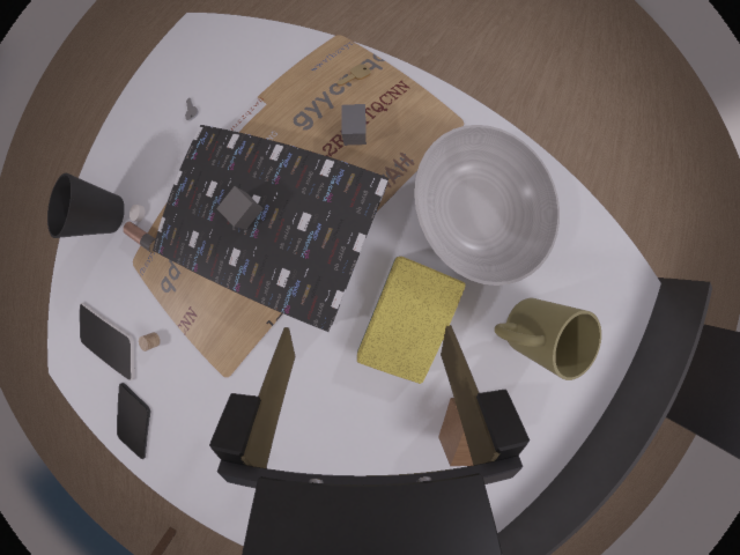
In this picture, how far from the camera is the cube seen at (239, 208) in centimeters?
The cube seen at (239, 208) sits about 21.6cm away.
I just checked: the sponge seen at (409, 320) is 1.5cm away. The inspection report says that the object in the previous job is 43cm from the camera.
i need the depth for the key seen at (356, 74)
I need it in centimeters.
Close to 25.8cm.
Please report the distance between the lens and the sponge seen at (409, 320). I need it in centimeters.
It looks closer to 25.4cm, so I'd double-check that 1.5cm.
